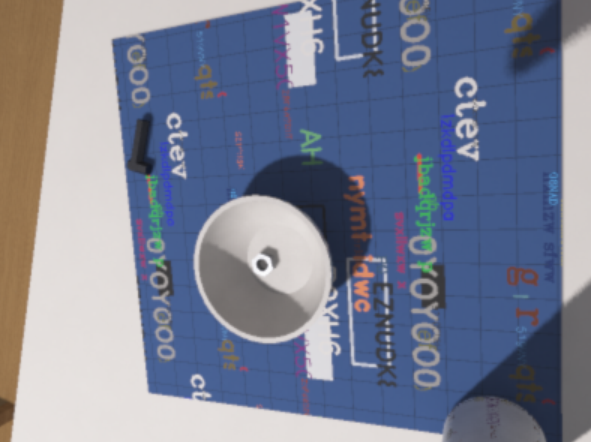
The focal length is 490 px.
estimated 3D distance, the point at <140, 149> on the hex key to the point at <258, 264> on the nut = 11.5 cm
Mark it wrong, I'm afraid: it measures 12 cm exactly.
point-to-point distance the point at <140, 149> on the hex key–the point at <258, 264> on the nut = 12 cm
